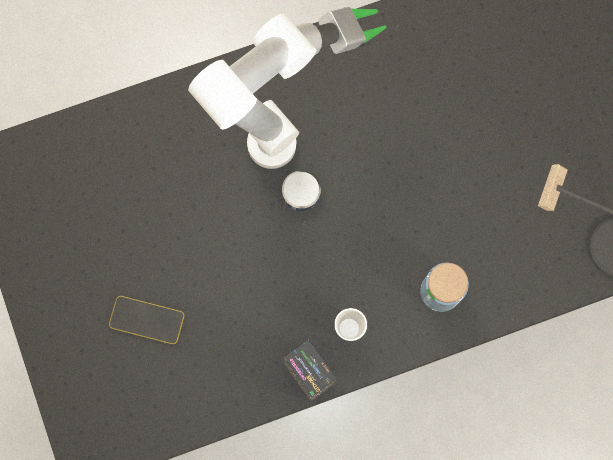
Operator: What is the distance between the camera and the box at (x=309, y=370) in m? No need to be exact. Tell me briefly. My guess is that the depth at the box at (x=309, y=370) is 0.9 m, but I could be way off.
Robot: It's roughly 2.5 m from the lens.
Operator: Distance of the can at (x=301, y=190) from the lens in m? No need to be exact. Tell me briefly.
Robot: Approximately 2.7 m.
